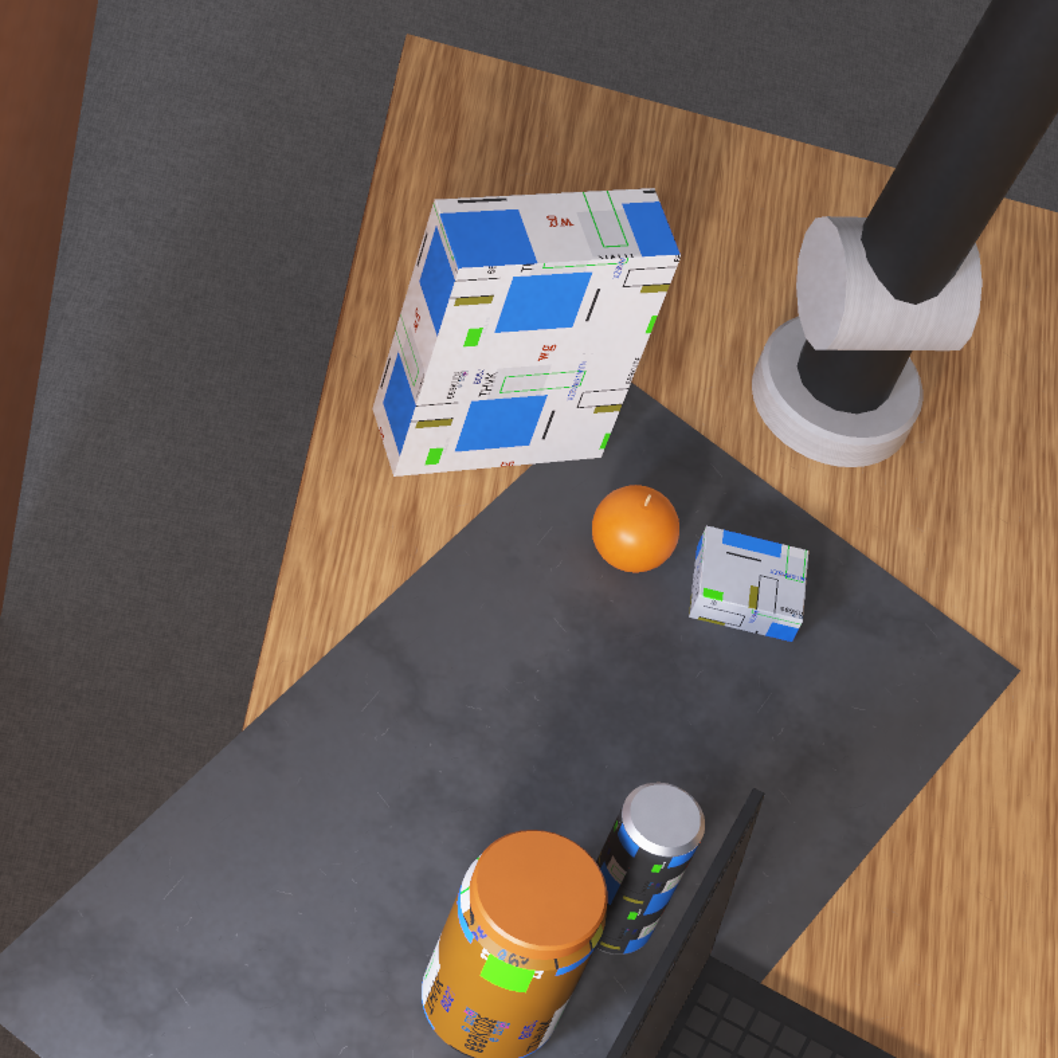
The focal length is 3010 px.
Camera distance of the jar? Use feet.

5.8 ft

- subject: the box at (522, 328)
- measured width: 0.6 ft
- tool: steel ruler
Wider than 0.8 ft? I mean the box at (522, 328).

No

